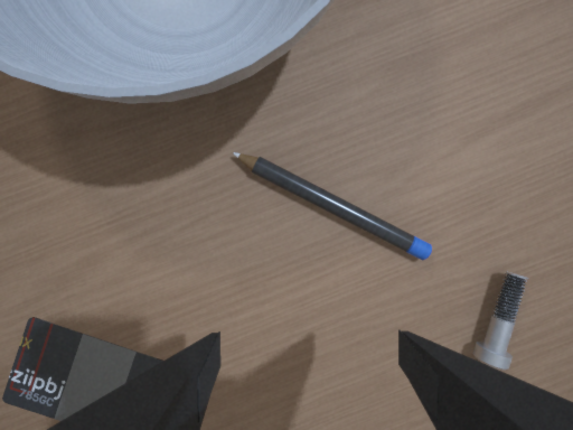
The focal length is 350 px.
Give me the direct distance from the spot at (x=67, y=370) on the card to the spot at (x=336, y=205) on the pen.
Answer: Estimated: 0.182m.
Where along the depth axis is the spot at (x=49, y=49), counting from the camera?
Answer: That's 0.158m.
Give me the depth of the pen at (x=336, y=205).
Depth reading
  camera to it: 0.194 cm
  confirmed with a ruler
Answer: About 0.194m, going by the photo. Is 0.194 cm a typo?
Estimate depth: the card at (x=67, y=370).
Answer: Maybe 0.206m.
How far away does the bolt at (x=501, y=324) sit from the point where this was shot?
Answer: Somewhere near 0.197m.
